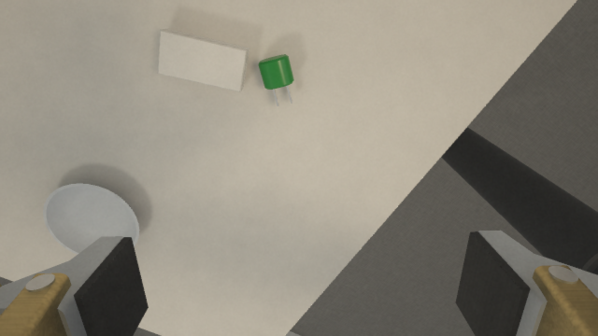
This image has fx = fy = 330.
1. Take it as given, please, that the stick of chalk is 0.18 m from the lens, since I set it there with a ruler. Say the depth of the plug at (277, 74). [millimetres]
280 millimeters or so.
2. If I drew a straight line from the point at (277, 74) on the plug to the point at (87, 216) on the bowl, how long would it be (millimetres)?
Somewhere around 262 millimeters.
